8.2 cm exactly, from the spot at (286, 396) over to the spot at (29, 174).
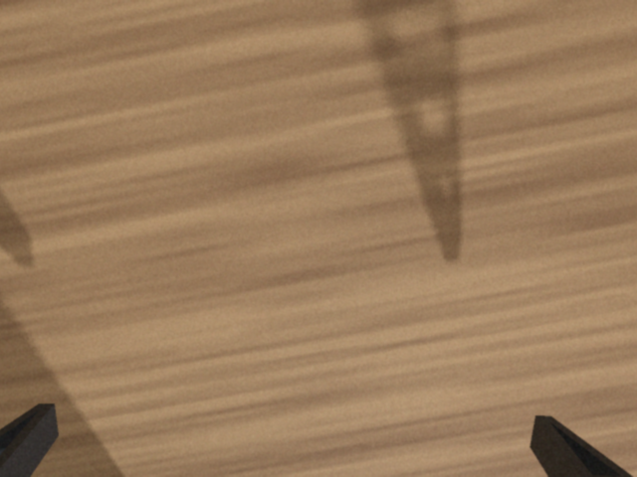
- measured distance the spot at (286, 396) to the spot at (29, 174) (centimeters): 8.2
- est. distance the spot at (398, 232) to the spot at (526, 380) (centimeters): 5.4
